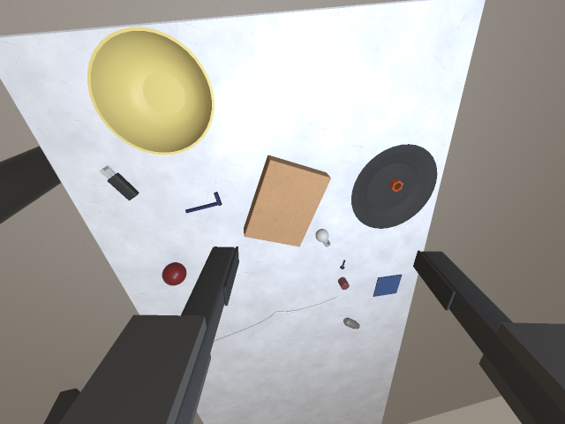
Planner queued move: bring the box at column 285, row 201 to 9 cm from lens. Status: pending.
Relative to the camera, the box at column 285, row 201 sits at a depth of 40 cm.
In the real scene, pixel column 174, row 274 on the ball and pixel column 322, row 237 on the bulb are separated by 26 cm, point to point.
